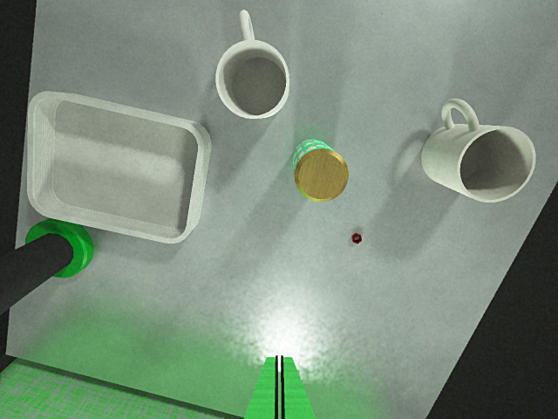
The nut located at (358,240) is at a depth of 473mm.
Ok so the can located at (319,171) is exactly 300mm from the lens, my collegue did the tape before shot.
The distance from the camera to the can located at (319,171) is 300mm.
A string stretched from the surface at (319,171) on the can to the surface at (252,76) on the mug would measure 171mm.
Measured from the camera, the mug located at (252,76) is 394mm away.
